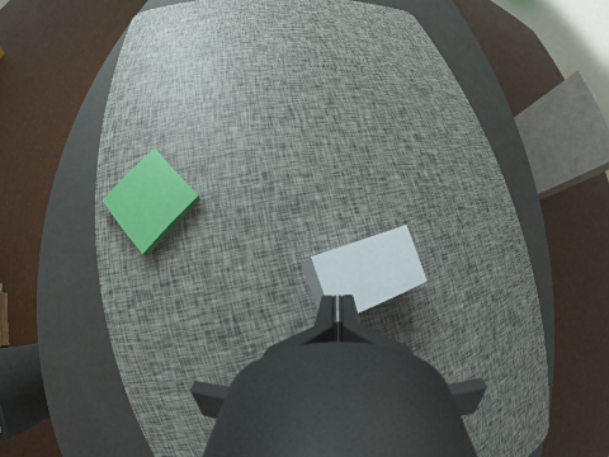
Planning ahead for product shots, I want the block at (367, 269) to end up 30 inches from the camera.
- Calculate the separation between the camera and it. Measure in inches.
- Around 6 inches.
